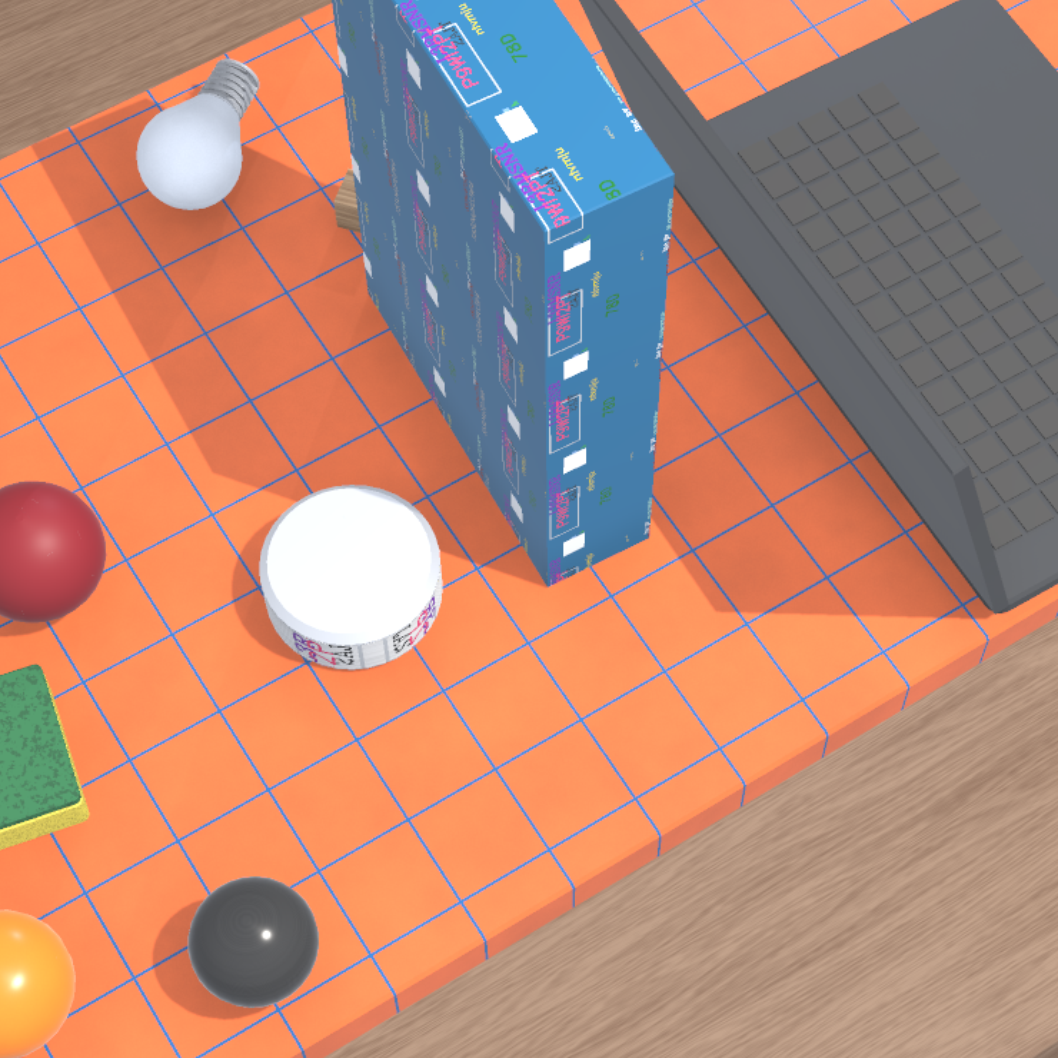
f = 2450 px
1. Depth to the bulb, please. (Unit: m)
1.241 metres.
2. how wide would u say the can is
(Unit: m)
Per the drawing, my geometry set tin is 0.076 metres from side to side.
0.083 metres.
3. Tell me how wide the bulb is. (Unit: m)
0.046 metres.
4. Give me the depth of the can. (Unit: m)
1.148 metres.
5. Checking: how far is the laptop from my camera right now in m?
1.255 metres.
